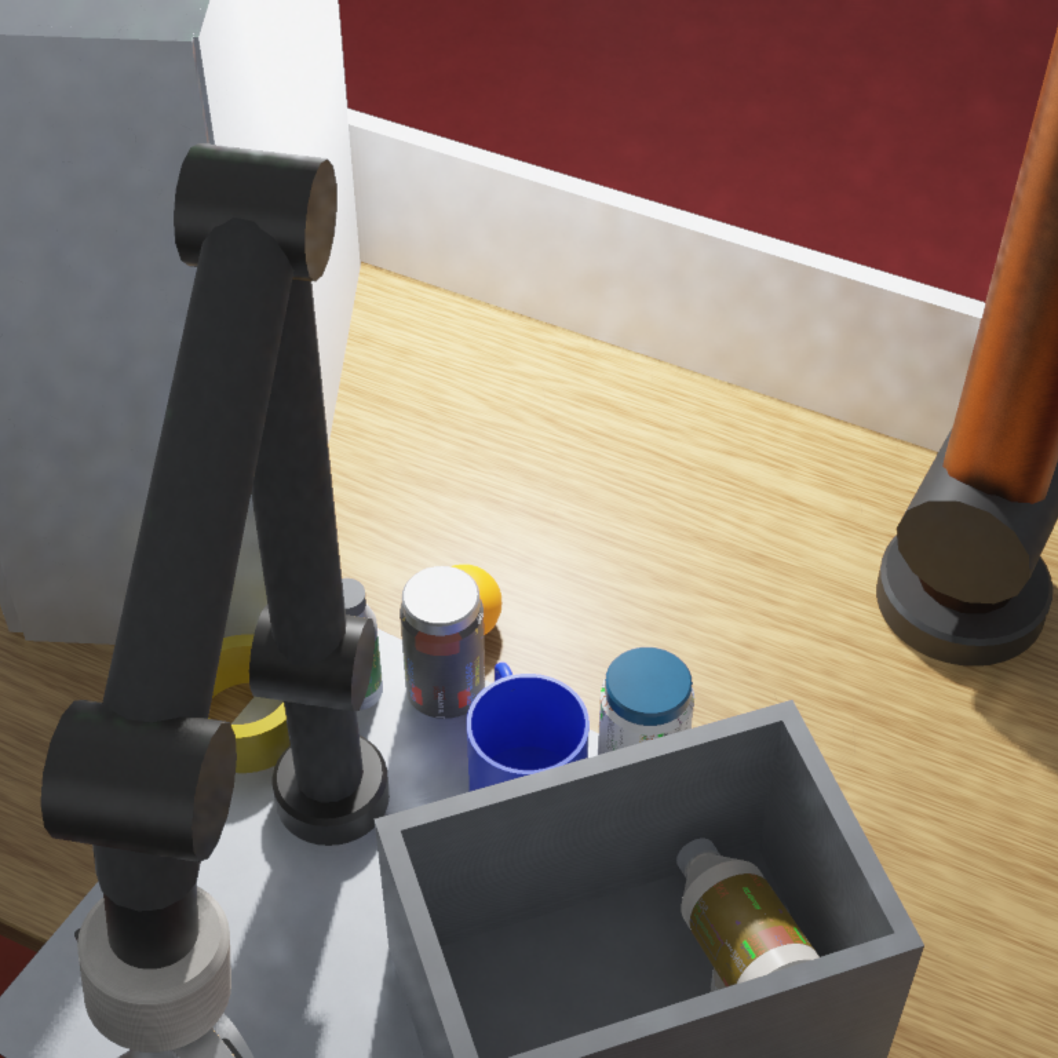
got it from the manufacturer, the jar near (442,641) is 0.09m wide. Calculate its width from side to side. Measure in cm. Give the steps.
Actual size ≈ 9.0 cm (from the question)
So the width is 9.0 cm.
